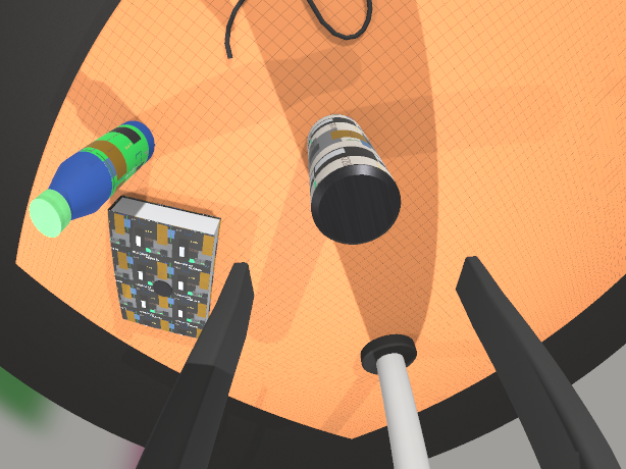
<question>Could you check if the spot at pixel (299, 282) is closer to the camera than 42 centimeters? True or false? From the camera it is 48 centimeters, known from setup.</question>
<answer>false</answer>
